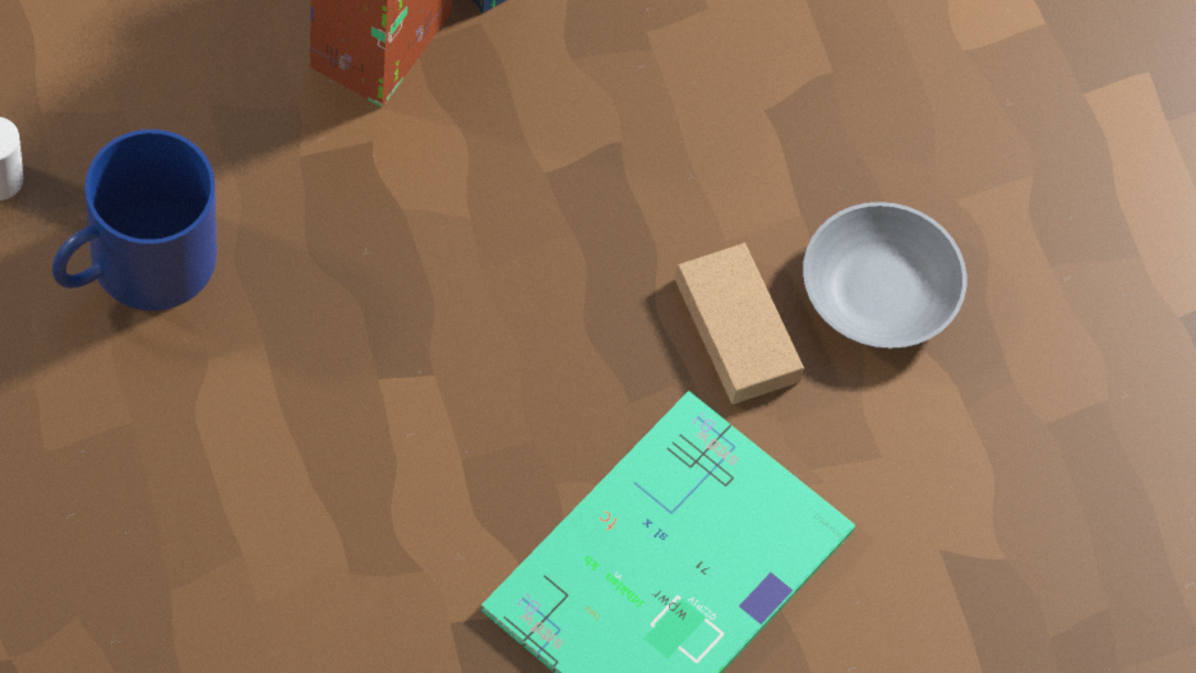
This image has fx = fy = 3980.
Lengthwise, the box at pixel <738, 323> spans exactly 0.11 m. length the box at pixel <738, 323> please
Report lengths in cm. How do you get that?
Physical size = 11.0 cm (as stated)
Answer: 11.0 cm
